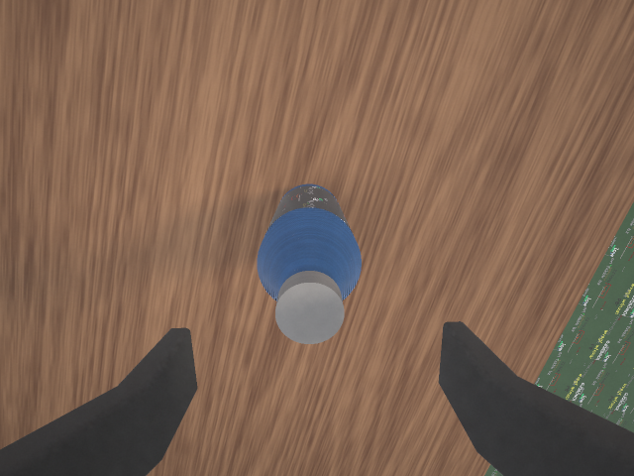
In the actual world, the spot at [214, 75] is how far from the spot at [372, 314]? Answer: 28 centimetres
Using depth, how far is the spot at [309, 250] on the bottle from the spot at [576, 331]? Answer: 128.8 centimetres
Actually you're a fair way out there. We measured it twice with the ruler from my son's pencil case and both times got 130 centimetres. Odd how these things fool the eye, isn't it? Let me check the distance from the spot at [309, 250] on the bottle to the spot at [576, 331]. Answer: 130 centimetres
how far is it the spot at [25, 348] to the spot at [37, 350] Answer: 1.2 centimetres
